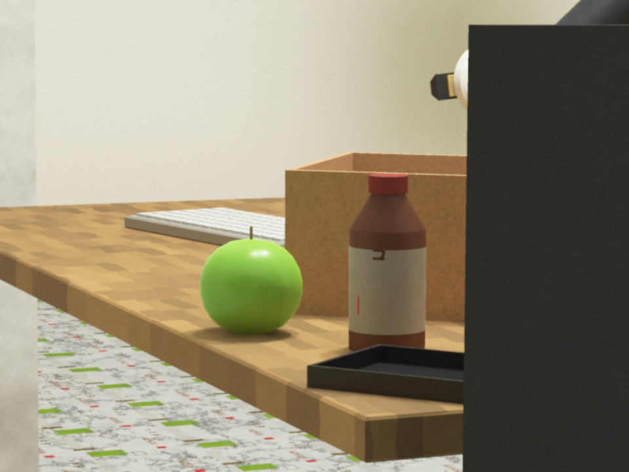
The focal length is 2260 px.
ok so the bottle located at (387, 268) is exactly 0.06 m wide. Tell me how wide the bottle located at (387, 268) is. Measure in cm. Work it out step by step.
True size ≈ 6.0 cm (as stated)
There's nothing to calculate: the width is 6.0 cm.
